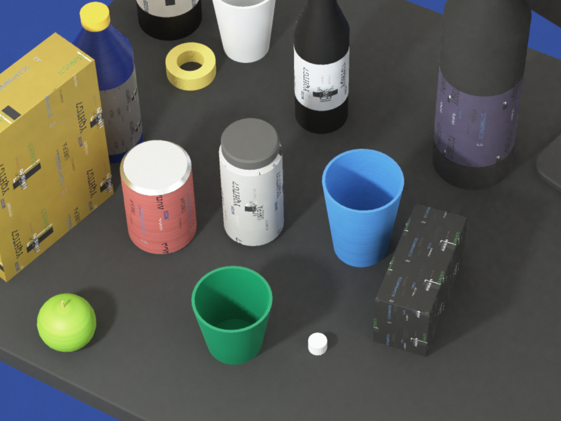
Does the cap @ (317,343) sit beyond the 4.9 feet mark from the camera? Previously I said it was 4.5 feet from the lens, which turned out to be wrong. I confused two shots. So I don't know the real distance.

Yes

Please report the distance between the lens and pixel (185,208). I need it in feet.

6.1 feet

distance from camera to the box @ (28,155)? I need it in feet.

5.9 feet

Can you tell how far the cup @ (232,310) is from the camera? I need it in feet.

6.1 feet

